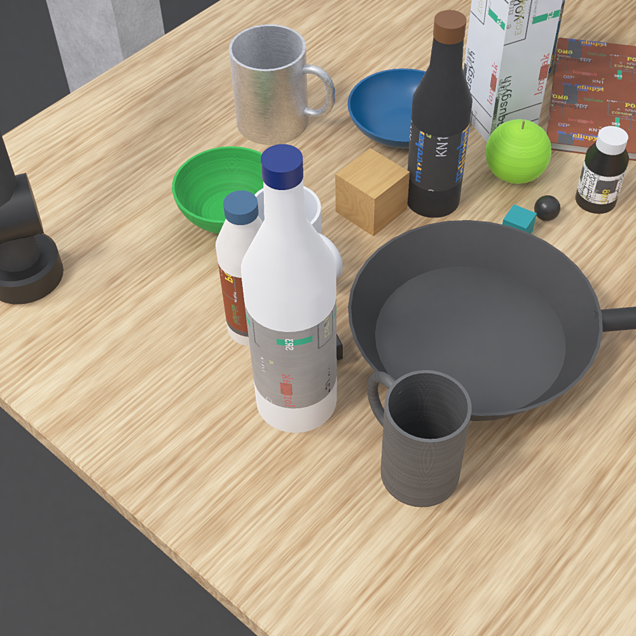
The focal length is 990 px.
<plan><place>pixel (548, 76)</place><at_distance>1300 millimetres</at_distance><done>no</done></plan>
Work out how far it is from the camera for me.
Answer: The depth of pixel (548, 76) is 1236 millimetres.
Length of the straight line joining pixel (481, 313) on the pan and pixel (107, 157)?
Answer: The distance from pixel (481, 313) on the pan to pixel (107, 157) is 477 millimetres.
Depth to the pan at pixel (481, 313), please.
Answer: The pan at pixel (481, 313) has a depth from the camera of 993 millimetres.
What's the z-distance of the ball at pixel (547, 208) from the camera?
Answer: In camera coordinates, the ball at pixel (547, 208) has a depth of 1058 millimetres.
